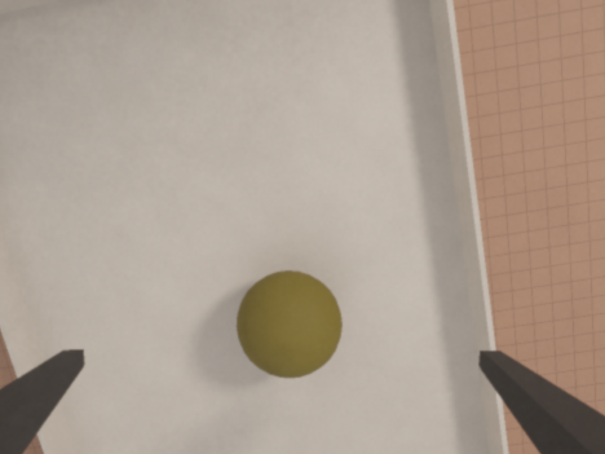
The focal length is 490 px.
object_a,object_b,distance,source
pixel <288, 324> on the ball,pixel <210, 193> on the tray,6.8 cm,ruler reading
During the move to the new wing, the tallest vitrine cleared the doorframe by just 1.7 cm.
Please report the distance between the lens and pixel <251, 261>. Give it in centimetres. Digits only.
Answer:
21.5
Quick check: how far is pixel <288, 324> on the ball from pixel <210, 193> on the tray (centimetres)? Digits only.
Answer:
6.8
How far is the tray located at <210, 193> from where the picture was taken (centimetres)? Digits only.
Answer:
20.8
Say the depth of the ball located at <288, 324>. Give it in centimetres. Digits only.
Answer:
17.7
